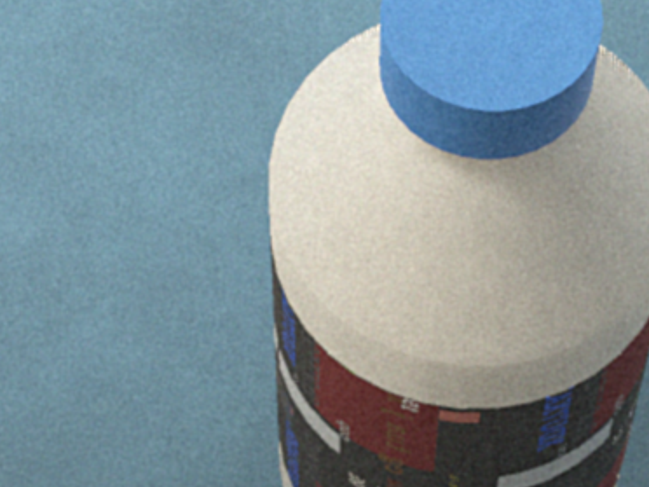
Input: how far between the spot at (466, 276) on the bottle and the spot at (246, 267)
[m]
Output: 0.135
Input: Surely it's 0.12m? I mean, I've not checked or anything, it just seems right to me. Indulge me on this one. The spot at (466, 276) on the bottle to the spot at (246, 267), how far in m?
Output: 0.135
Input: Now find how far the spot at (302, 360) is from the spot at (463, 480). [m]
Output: 0.032
